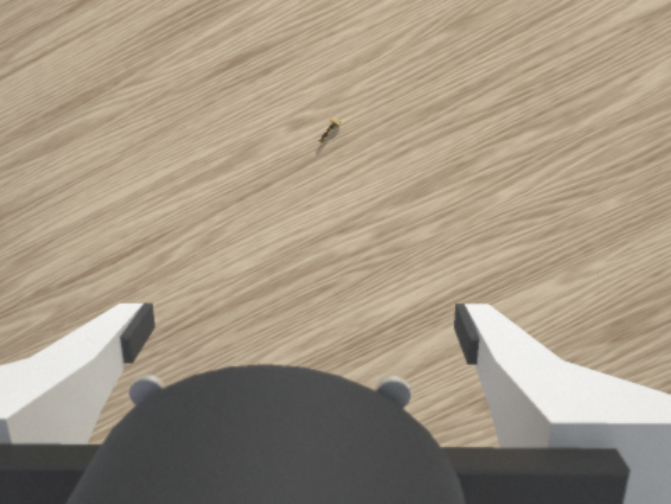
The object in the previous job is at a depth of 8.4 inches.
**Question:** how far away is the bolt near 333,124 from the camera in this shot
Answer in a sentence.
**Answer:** It's about 15.3 inches away.

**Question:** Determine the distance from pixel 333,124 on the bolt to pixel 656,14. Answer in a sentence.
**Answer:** It's about 7.9 inches.

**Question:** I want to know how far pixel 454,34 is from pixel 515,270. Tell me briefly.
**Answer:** 6.2 inches or so.

